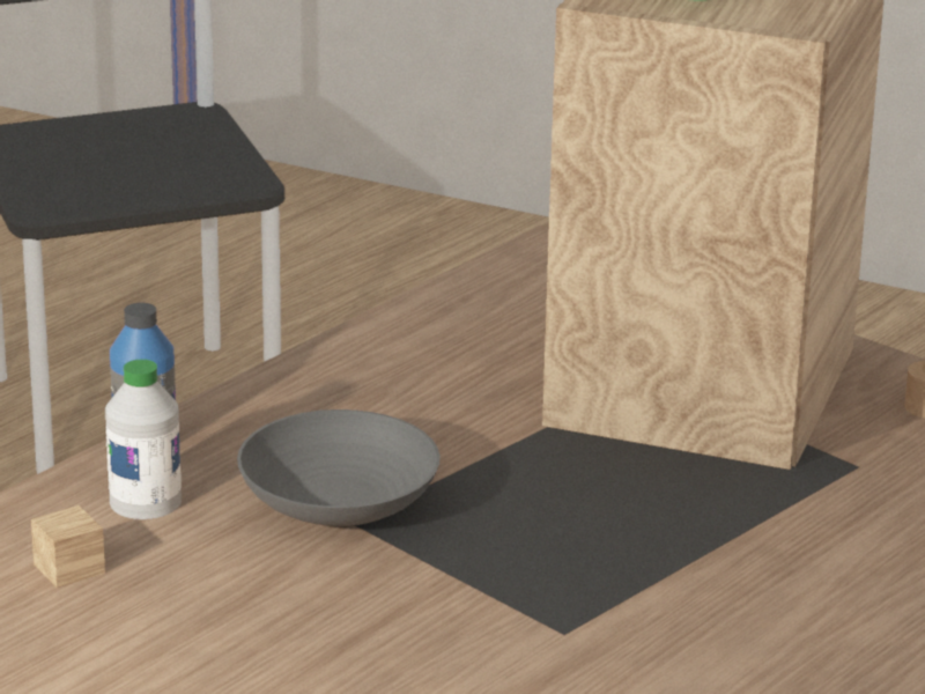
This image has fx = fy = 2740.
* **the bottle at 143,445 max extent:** 0.5 ft
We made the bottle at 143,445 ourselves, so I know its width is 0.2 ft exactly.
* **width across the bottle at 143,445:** 0.2 ft
